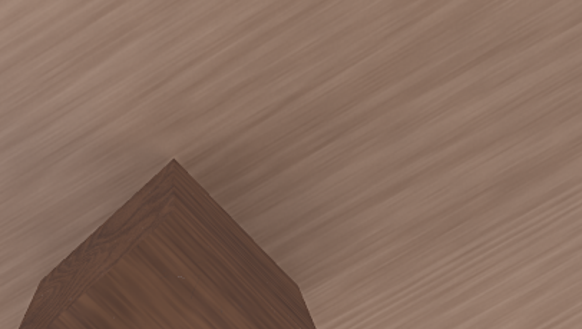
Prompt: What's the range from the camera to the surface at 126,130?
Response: It's about 0.178 m away.

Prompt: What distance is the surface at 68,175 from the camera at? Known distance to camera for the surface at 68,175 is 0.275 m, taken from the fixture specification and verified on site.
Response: 0.275 m.

